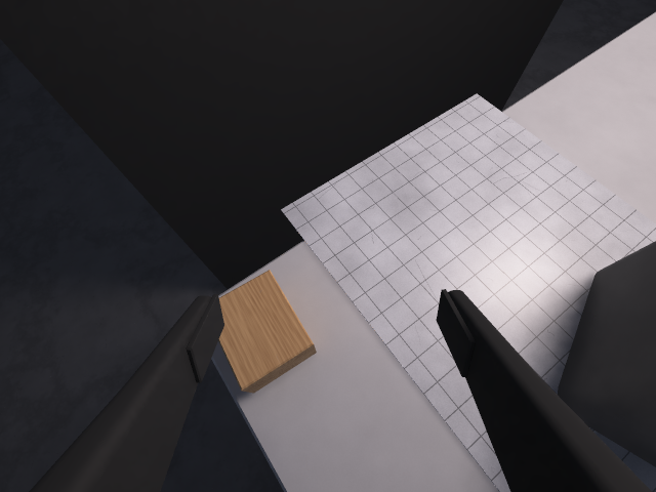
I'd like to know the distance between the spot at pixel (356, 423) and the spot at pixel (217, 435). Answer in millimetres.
684 mm.
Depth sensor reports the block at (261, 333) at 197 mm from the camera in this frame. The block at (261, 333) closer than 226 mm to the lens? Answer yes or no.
Yes.
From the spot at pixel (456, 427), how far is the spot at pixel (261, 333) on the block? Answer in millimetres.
134 mm.
